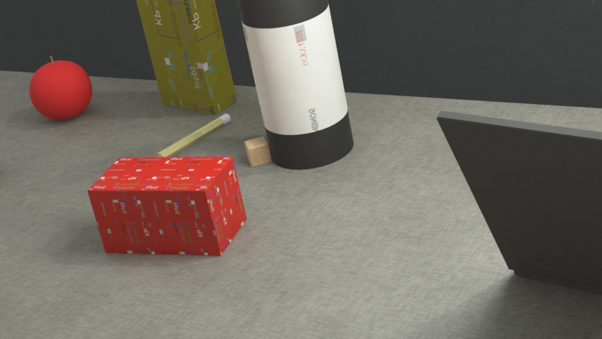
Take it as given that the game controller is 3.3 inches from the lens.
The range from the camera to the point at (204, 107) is 56.3 inches.
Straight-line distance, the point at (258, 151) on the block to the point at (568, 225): 17.5 inches.
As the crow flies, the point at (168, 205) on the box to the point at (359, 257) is 7.1 inches.
